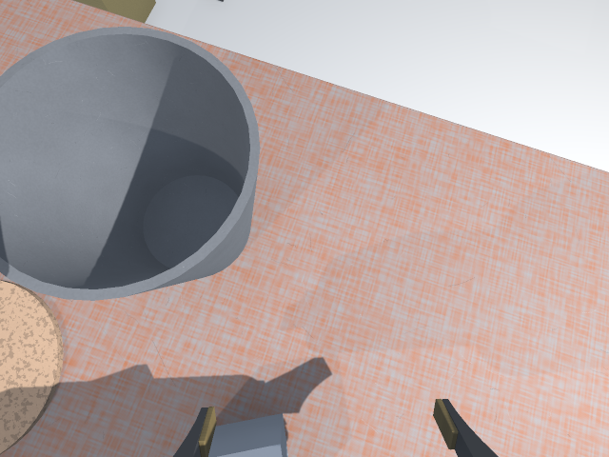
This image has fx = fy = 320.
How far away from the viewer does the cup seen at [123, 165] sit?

Approx. 15.7 centimetres

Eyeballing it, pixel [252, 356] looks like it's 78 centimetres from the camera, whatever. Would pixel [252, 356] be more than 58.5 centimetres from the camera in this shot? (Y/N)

N

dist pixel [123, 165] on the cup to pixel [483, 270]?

Approx. 20.2 centimetres

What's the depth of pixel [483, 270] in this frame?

Approx. 18.9 centimetres

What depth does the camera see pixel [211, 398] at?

Approx. 16.7 centimetres

